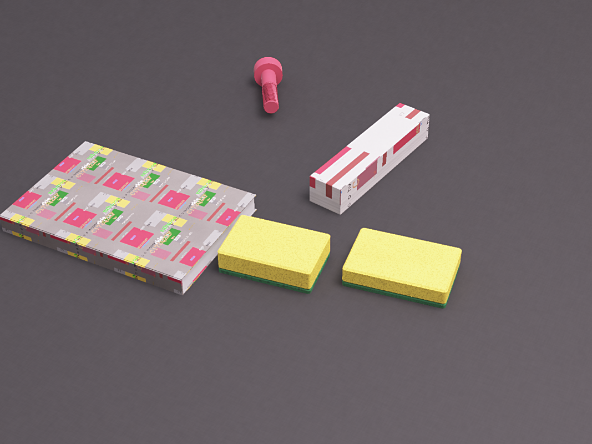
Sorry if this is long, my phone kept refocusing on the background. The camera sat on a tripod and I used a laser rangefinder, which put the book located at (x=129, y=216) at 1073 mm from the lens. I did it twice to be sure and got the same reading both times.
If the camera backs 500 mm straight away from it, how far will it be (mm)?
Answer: 1573 mm
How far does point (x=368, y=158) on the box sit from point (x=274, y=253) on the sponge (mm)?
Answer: About 174 mm
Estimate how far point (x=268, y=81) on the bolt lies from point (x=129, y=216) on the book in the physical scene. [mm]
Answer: About 275 mm
